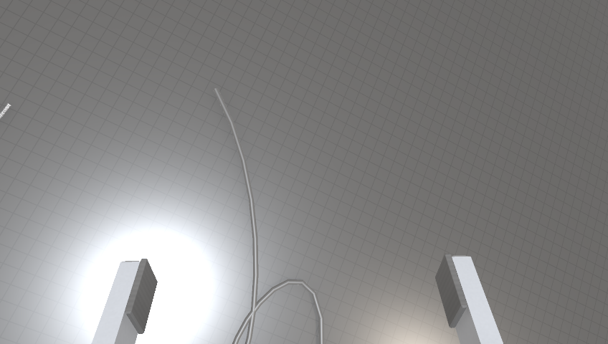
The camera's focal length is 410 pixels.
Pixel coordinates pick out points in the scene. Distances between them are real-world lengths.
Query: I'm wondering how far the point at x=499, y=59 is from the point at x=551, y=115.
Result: 93 millimetres
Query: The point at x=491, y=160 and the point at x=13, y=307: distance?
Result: 481 millimetres
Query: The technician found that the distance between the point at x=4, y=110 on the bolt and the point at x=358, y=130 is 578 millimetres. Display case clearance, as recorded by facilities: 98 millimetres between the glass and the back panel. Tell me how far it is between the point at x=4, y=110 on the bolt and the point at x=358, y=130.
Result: 578 millimetres
